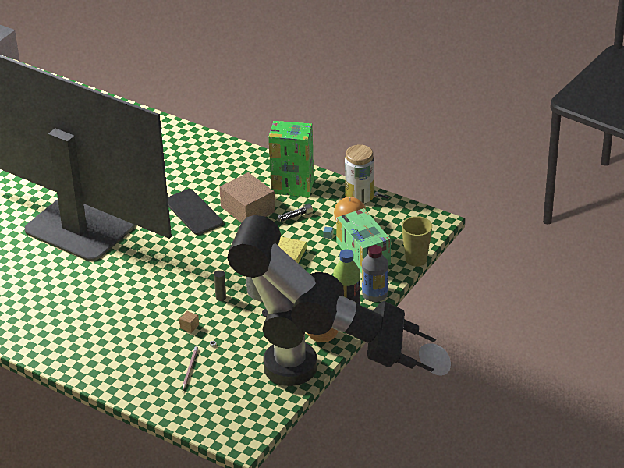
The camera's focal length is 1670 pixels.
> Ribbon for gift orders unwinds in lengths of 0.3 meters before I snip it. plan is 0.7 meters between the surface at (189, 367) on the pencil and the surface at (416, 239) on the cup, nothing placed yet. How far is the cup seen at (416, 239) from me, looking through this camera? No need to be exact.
About 3.7 meters.
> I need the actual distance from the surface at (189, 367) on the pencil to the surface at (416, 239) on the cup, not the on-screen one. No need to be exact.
About 0.6 meters.
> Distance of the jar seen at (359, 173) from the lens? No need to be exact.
About 3.9 meters.
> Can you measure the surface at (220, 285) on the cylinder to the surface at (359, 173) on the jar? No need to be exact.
About 0.5 meters.
